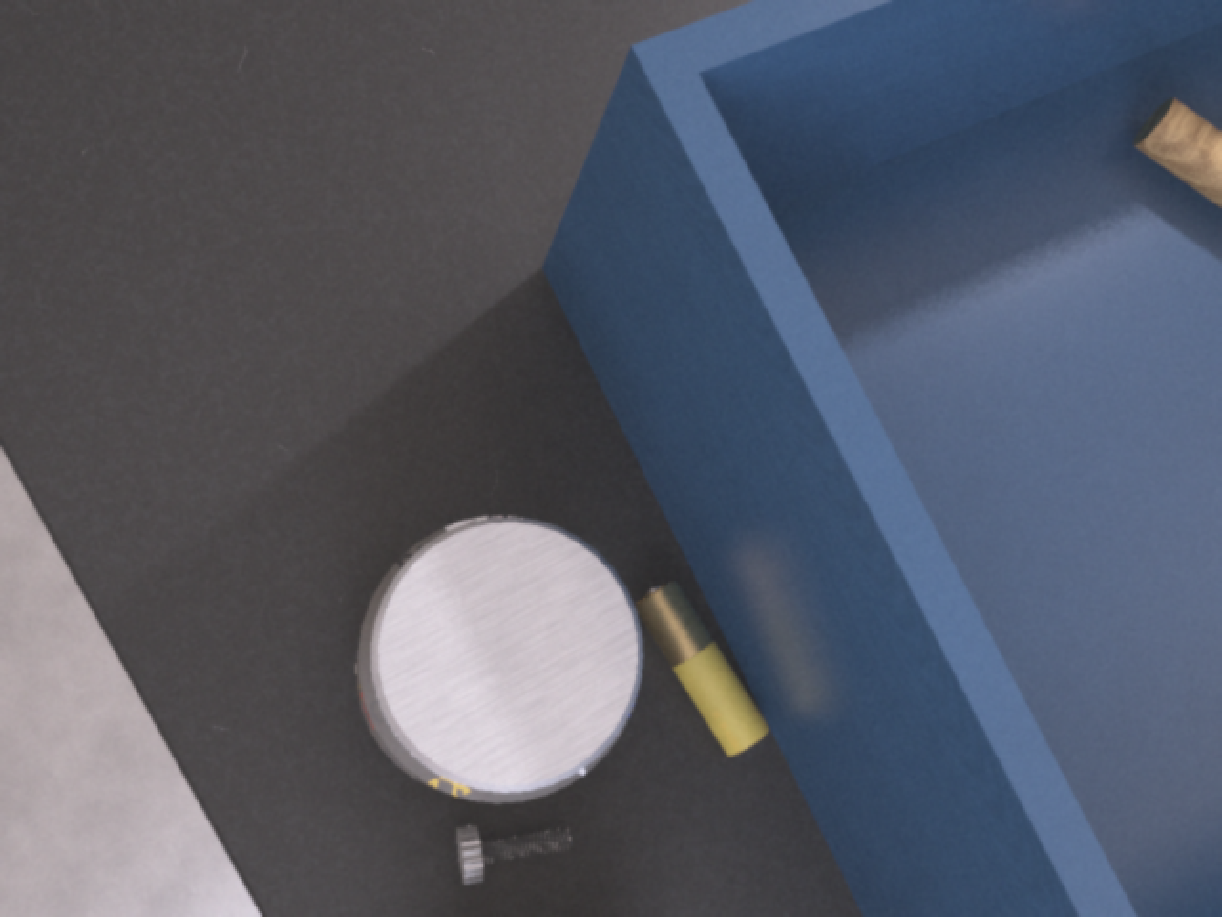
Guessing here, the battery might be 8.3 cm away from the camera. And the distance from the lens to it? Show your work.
Real span ≈ 6.6 cm
Opposite edges: (651, 589), (750, 744)
Span in the image = sqrt((750 - 651)^2 + (744 - 589)^2) = 184 px
Focal length ≈ 1330 px
Depth = focal length * real span / span in the image = 1330 * 6.6 / 184 = 47.7 cm
